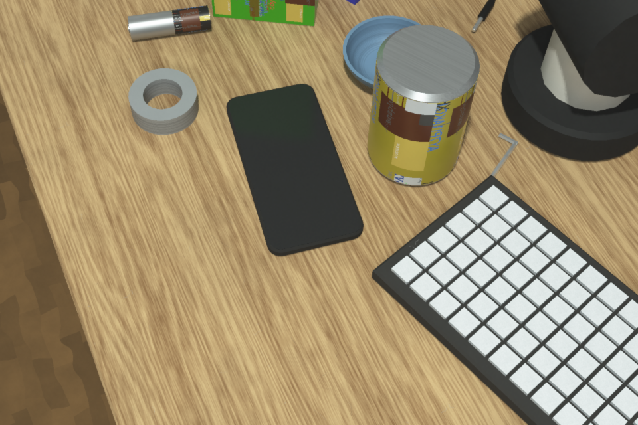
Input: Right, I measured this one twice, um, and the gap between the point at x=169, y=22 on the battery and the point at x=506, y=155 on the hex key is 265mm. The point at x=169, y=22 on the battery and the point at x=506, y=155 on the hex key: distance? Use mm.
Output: 265mm
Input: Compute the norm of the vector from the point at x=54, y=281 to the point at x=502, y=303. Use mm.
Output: About 1061mm
